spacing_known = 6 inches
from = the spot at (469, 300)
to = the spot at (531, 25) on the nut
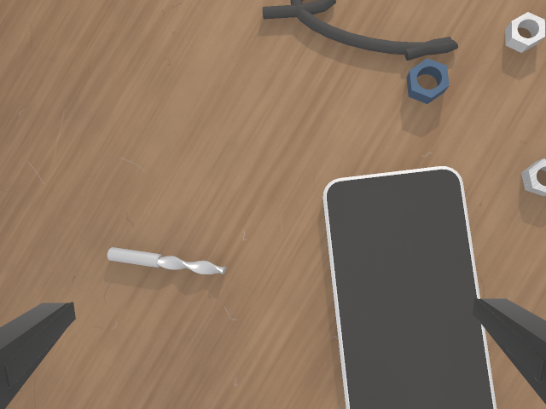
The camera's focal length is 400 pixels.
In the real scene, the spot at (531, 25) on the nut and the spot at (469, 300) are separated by 6 inches, point to point.
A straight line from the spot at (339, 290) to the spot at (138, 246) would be 5 inches long.
